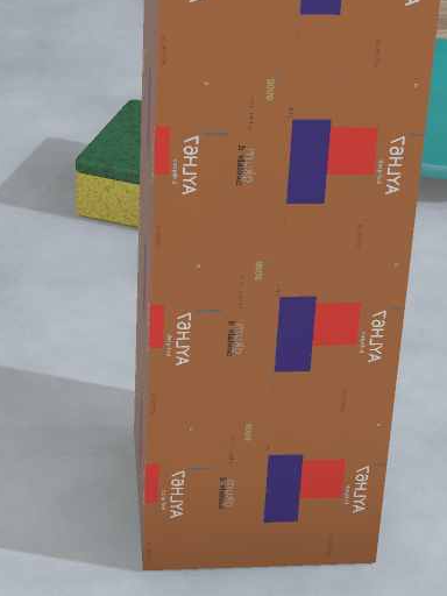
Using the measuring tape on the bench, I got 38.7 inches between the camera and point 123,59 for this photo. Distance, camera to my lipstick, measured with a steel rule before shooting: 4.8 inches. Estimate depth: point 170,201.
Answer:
Approx. 21 inches
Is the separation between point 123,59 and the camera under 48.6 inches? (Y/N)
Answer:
Y
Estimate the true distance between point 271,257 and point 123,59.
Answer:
Approx. 18 inches
